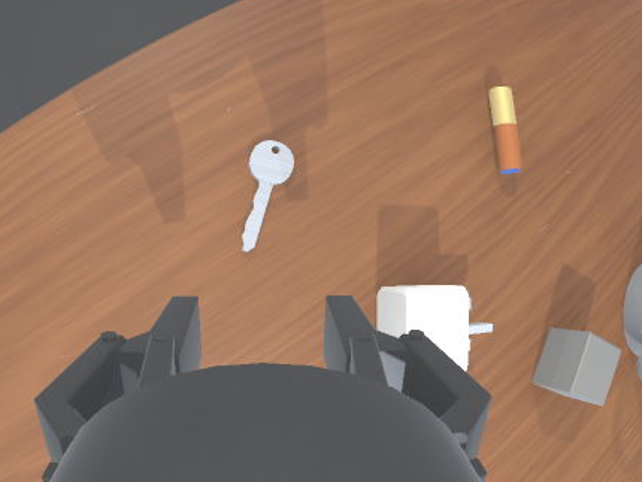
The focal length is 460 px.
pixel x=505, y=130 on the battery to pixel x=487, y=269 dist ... 7.9 cm
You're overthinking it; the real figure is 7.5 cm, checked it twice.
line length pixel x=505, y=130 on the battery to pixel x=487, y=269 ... 7.5 cm
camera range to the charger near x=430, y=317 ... 18.7 cm
